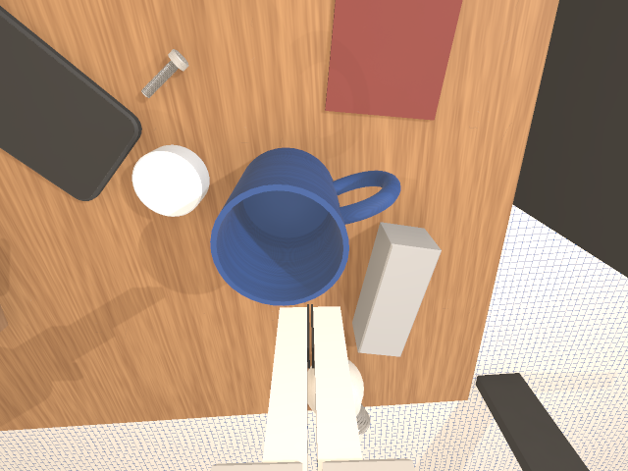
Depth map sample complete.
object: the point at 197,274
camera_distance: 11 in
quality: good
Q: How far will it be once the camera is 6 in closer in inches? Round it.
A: 5 in
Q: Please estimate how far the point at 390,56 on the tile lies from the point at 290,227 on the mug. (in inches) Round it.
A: ~5 in
